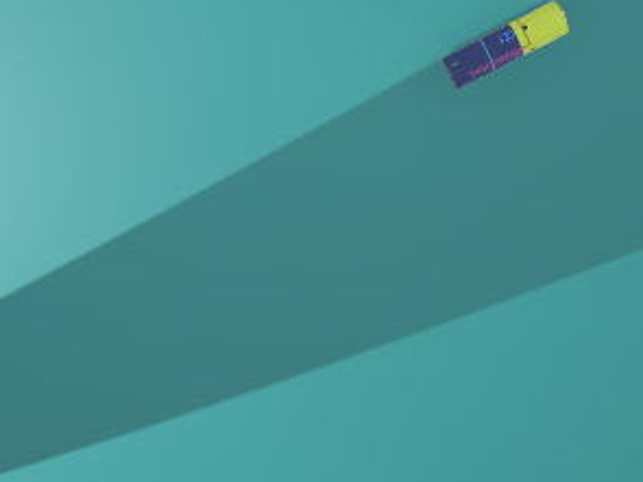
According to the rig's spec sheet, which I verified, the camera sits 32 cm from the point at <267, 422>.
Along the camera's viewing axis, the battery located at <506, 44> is 23.1 cm out.
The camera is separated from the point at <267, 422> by 32 cm.
